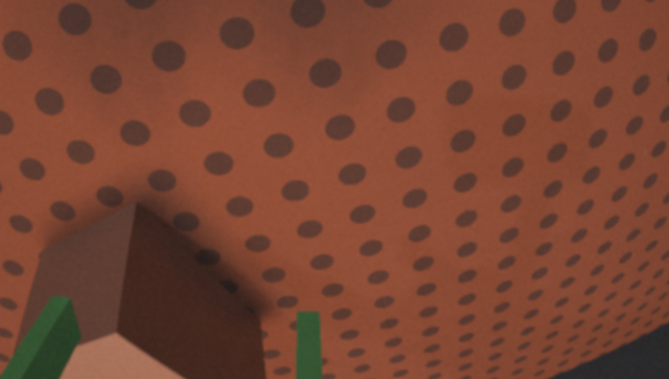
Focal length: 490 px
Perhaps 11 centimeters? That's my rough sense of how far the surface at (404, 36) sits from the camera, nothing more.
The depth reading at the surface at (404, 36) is 15.5 centimeters.
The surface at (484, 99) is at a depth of 17.8 centimeters.
